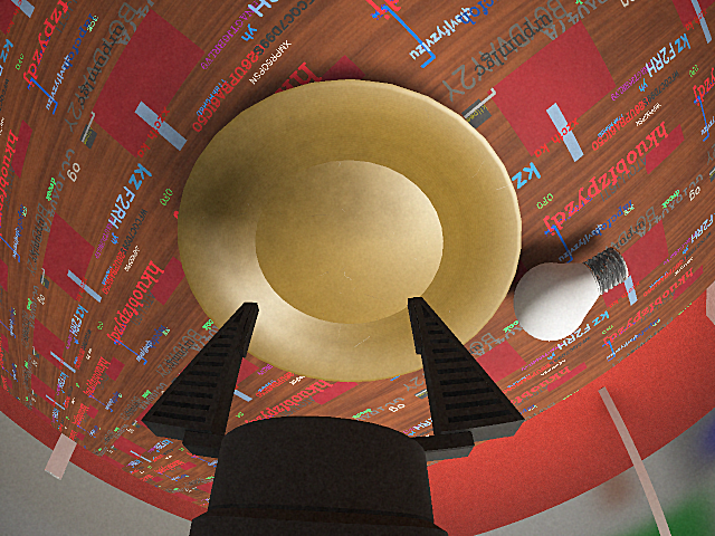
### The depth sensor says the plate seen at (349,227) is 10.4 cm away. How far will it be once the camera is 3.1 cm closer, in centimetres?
7.3 cm

